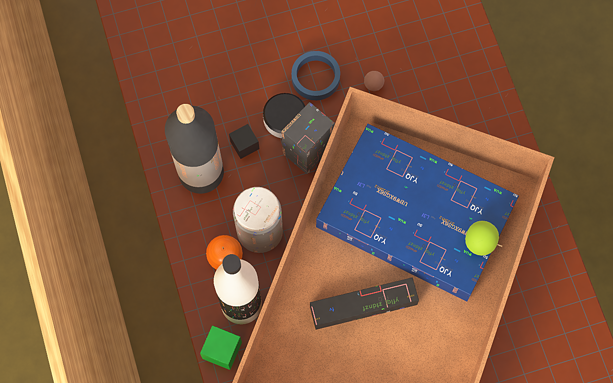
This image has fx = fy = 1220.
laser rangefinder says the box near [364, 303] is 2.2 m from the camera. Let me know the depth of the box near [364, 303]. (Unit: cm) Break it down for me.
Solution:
Distance = 220.0 cm, as given
There's nothing to calculate: the depth is 220.0 cm.
